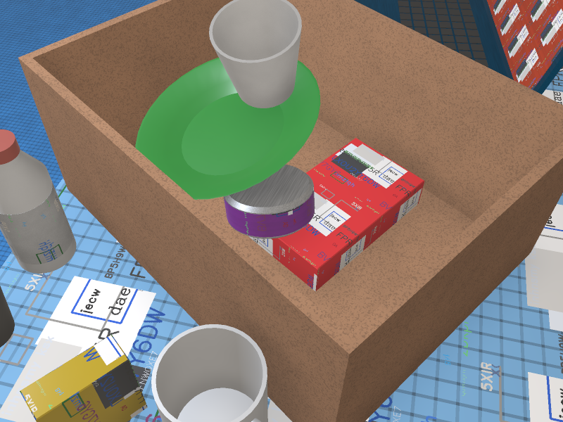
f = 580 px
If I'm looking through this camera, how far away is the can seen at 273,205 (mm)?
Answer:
515mm
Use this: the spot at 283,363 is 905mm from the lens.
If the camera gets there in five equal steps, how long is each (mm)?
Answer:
181mm
